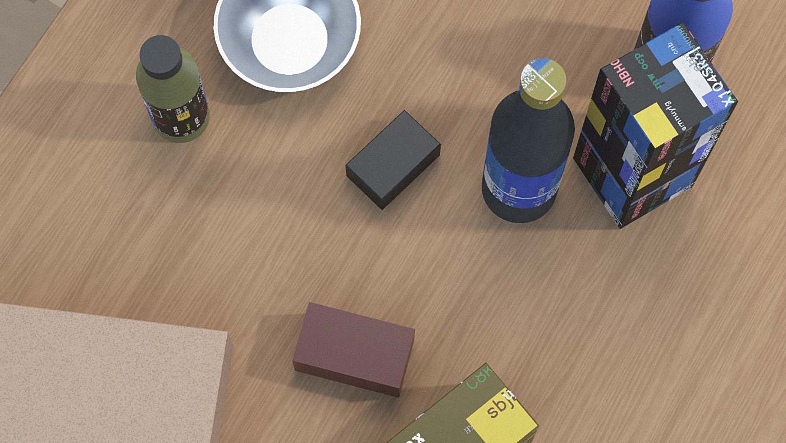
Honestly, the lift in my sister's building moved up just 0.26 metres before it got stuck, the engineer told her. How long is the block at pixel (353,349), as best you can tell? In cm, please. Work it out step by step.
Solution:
Depth ≈ 129.6 cm
Edge pixels: (299, 335), (408, 363)
Size in the image = √((408 - 299)² + (363 - 335)²) = 113 px
Focal length ≈ 1740 px
Physical size = depth · size in the image / focal length = 129.6 · 113 / 1740 = 8.4 cm
